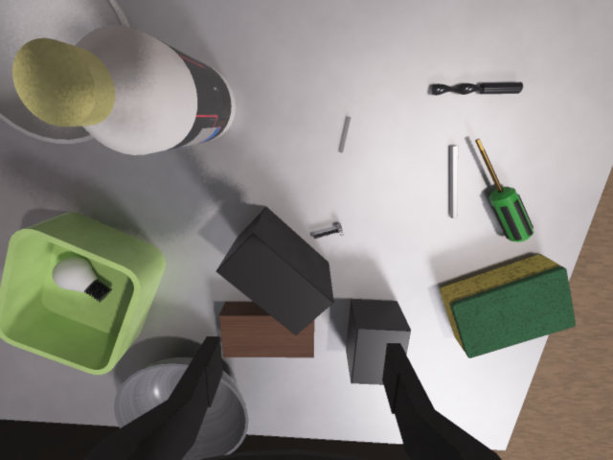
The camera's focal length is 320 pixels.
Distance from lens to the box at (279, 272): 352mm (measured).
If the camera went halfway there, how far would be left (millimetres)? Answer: That comes to 176mm.
